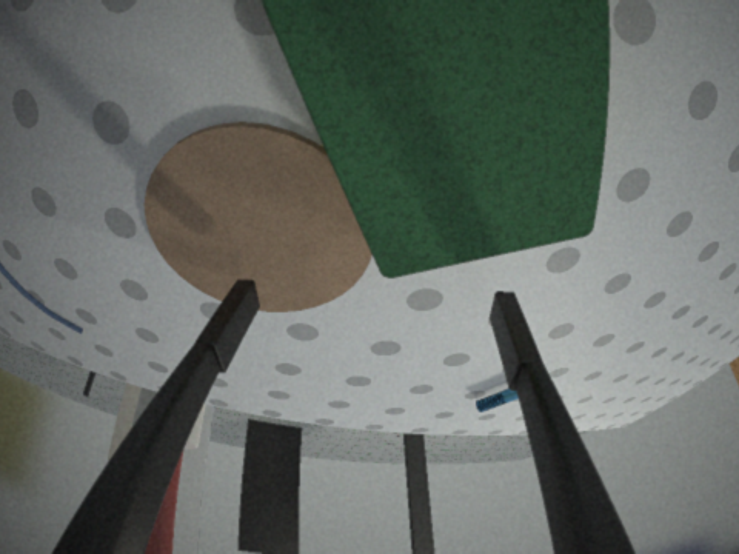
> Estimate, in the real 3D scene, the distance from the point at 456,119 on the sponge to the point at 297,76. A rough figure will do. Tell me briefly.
4cm or so.
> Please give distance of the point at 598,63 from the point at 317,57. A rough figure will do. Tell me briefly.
Roughly 6cm in a straight line.
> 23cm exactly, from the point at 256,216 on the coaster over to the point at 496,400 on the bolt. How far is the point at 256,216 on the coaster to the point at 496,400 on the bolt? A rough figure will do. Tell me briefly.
Straight line: 23cm.
